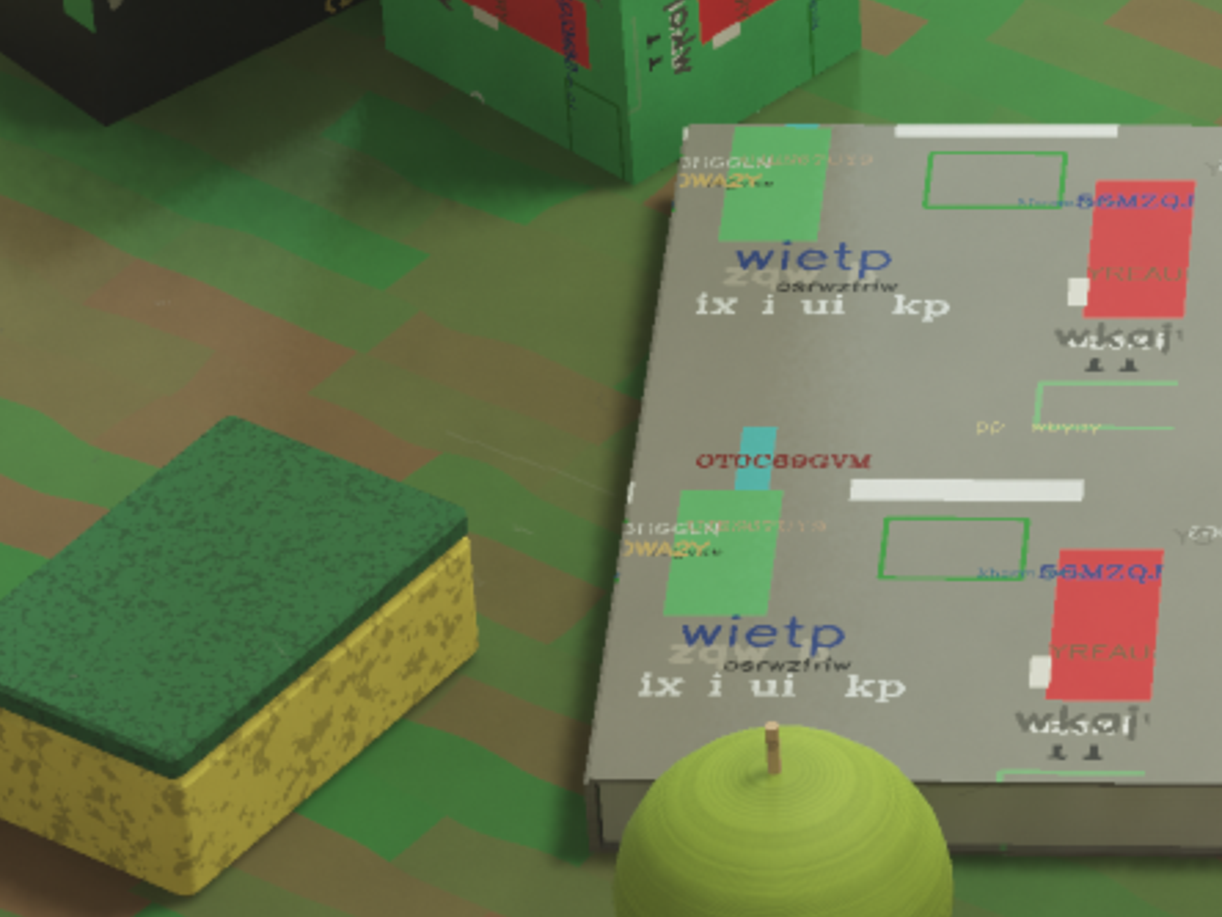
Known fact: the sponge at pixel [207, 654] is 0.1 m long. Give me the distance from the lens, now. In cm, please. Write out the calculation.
Physical size = 10.0 cm (your figure)
Edge pixels: (10, 820), (403, 483)
Apparent size = √((403 - 10)² + (820 - 483)²) = 518 px
Focal length ≈ 10610 px
Distance from the camera = focal length × physical size / apparent size = 10610 × 10.0 / 518 = 204.8 cm
